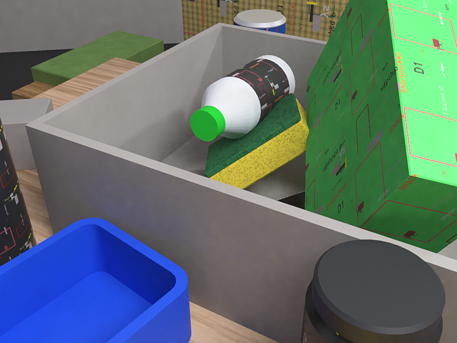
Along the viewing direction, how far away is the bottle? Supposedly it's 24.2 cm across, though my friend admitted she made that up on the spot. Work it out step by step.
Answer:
True size ≈ 5.6 cm
Edges: (223, 76), (259, 123)
Size in the image = √((259 - 223)² + (123 - 76)²) = 59 px
Focal length ≈ 510 px
Depth = focal length × true size / size in the image = 510 × 5.6 / 59 = 48.4 cm
